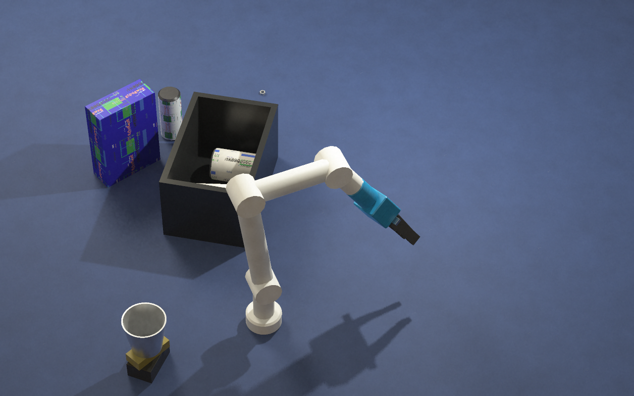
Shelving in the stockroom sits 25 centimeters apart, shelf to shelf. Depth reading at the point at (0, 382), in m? 2.84 m
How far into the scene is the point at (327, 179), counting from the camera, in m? 2.75 m
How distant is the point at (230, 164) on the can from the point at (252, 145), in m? 0.11 m
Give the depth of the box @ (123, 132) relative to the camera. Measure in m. 3.15 m
